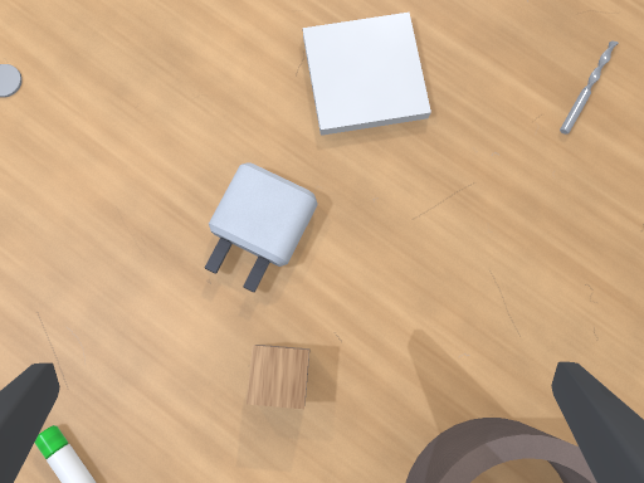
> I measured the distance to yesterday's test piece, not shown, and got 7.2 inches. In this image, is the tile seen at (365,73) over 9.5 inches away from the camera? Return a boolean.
true
